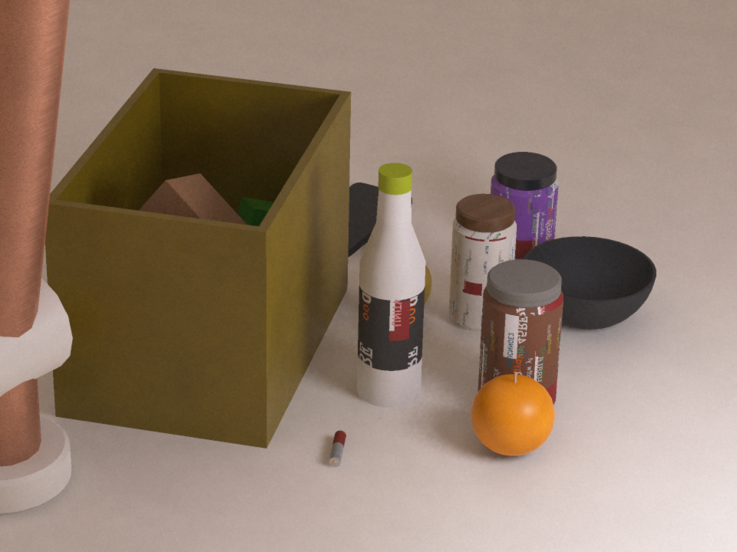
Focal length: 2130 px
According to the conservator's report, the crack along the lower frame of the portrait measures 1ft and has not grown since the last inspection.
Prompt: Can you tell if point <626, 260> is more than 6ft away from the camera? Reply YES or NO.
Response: YES

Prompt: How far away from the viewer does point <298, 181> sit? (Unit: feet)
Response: approximately 6ft

